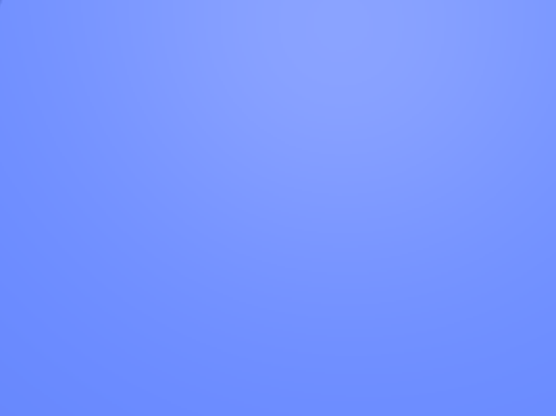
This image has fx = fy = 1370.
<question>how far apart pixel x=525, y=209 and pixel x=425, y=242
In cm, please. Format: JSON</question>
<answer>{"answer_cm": 2.3}</answer>
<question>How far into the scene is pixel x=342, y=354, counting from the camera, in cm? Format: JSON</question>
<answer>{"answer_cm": 30.5}</answer>
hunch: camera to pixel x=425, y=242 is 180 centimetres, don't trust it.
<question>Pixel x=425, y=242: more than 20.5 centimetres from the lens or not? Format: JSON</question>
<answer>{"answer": true}</answer>
